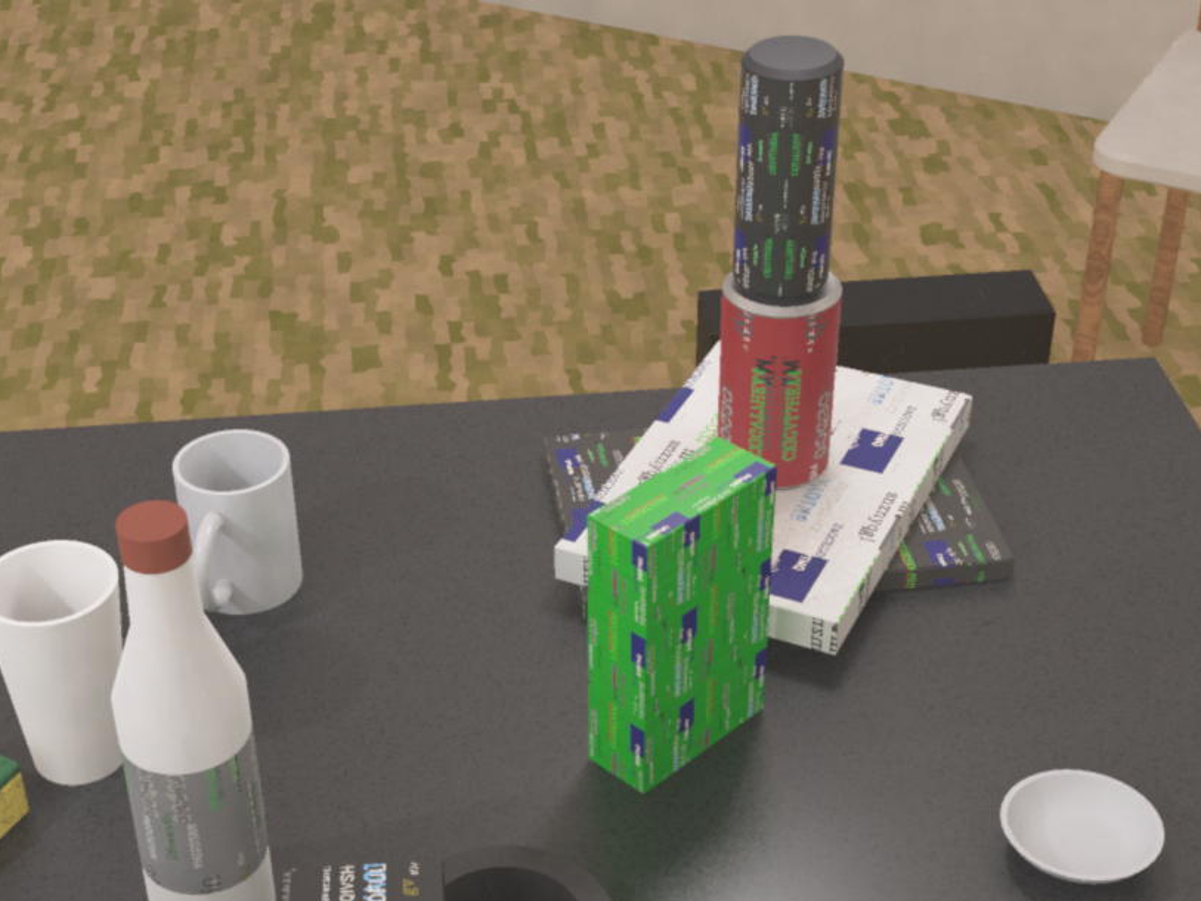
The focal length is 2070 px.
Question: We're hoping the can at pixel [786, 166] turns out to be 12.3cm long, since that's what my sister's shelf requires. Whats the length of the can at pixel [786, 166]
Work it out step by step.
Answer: Distance from the camera ≈ 110.7 cm
Opposite edges: (782, 299), (793, 35)
Apparent size = √((793 − 782)² + (299 − 35)²) = 264 px
Real size = distance from the camera × apparent size ÷ focal length = 110.7 × 264 ÷ 2070 = 14.1 cm
